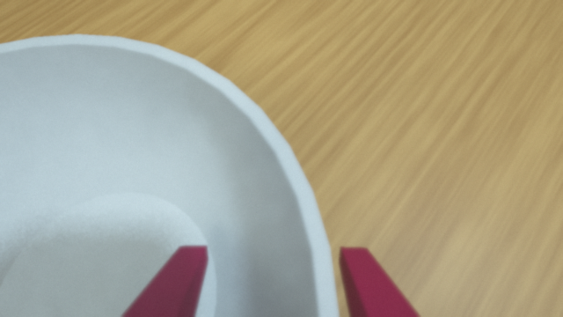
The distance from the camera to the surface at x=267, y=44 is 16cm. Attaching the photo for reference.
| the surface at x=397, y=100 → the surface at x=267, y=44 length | 7cm |
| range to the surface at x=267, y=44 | 16cm |
